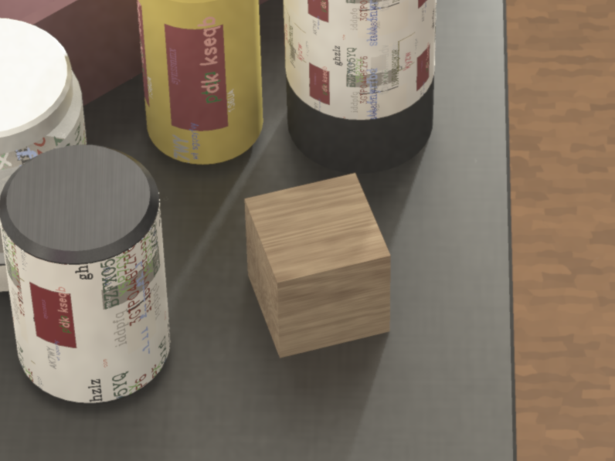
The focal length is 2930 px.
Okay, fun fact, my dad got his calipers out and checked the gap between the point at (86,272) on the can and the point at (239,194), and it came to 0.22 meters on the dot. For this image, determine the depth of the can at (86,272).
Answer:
1.61 meters
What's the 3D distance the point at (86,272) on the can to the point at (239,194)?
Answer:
0.22 meters
